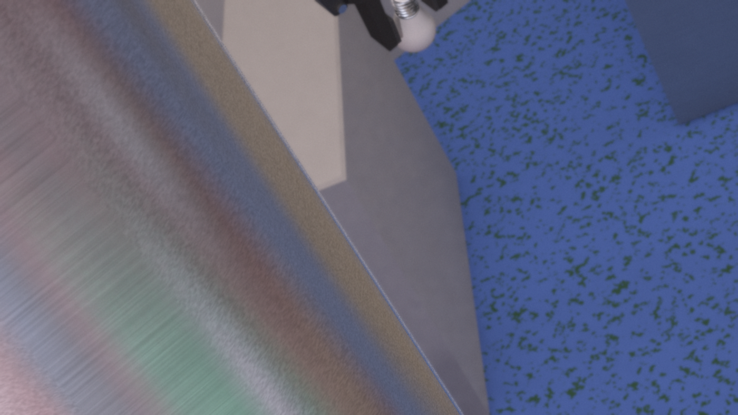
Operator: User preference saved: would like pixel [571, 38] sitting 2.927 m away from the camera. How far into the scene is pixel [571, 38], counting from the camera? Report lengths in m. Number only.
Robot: 2.547
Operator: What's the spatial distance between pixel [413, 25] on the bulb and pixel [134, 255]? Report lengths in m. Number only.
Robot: 0.569
